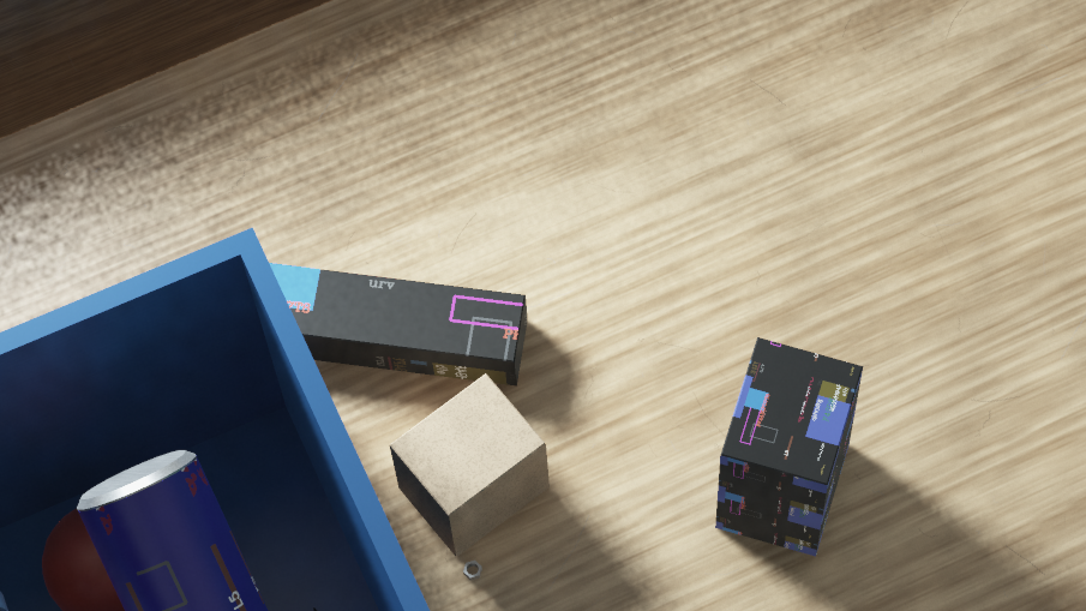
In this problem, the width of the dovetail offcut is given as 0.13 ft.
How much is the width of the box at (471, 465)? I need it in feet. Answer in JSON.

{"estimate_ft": 0.3}

